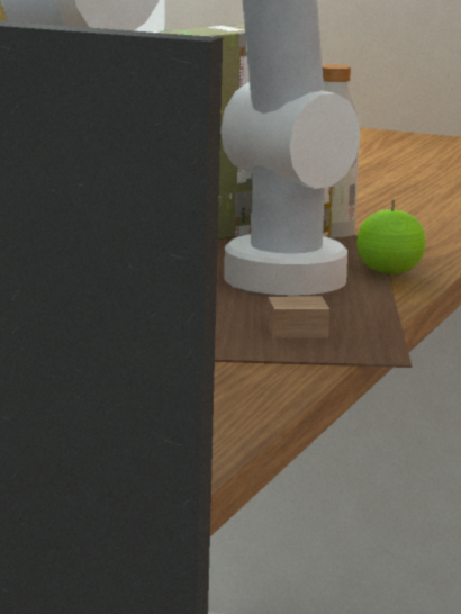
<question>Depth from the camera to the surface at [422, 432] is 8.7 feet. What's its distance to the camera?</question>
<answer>8.7 feet</answer>
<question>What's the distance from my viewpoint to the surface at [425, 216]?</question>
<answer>6.8 feet</answer>
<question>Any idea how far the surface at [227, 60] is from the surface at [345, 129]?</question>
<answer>0.7 feet</answer>
